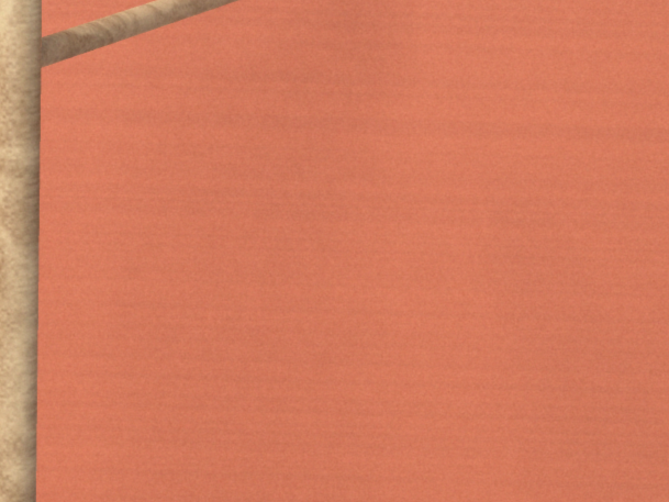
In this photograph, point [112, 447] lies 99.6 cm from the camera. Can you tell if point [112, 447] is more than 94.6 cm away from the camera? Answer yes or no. Yes
